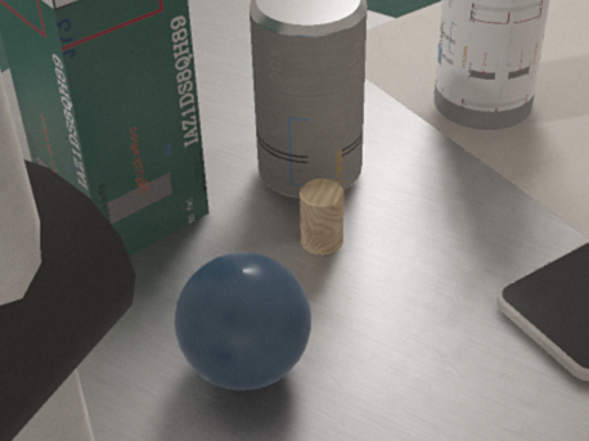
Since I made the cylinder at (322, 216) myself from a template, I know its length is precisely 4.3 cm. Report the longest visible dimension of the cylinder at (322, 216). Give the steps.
True size = 4.3 cm (your figure)
There's nothing to calculate: the length is 4.3 cm.
